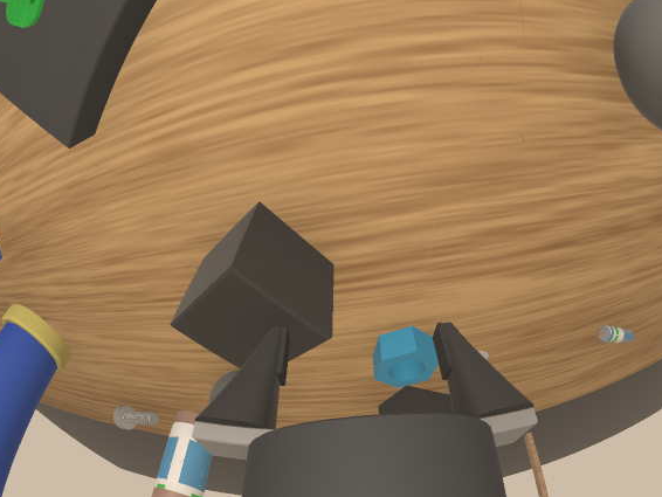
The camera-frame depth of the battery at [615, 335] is 19.7 centimetres.
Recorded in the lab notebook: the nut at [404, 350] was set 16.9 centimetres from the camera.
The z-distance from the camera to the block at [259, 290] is 10.3 centimetres.
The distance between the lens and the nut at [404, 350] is 16.9 centimetres.
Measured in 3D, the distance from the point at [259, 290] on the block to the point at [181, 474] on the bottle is 24.1 centimetres.
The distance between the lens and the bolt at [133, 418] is 26.2 centimetres.
